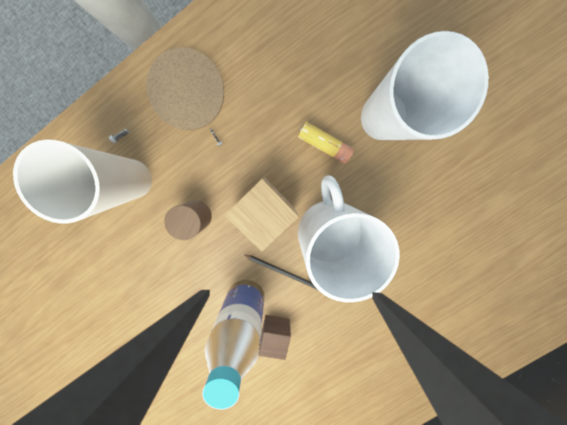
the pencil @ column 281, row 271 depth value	317 millimeters
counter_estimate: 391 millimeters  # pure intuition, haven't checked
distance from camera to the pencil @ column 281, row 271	317 millimeters
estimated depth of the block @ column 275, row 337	302 millimeters
